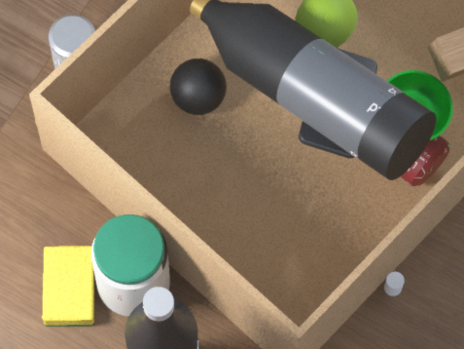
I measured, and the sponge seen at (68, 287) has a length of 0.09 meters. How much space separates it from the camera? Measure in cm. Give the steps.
Physical size = 9.0 cm, as given
Edge pixels: (68, 247), (68, 326)
Size in the image = 326 - 247 = 79 px
Focal length ≈ 1830 px
Depth = focal length · physical size / size in the image = 1830 · 9.0 / 79 = 208.5 cm
